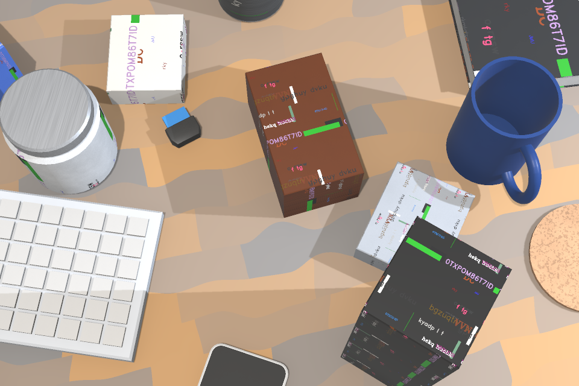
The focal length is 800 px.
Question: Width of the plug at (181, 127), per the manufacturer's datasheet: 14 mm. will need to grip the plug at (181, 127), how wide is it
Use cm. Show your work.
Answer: Actual size = 1.4 cm (from the question)
Answer: 1.4 cm
